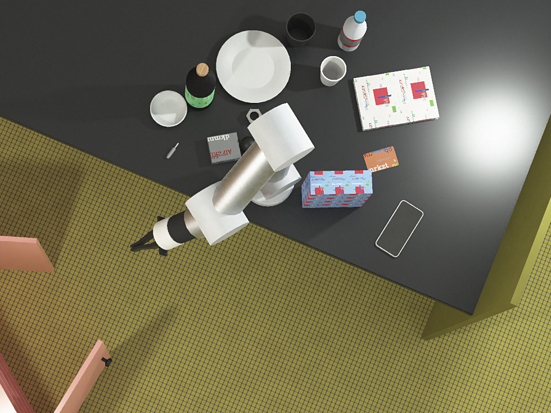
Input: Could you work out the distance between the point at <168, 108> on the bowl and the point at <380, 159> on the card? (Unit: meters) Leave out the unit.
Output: 0.59
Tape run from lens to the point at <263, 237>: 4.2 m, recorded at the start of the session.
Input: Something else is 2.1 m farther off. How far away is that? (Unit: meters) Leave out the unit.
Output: 6.3
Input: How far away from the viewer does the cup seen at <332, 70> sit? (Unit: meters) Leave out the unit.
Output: 3.59
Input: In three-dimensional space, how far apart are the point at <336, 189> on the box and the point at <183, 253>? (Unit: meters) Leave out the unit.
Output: 0.94
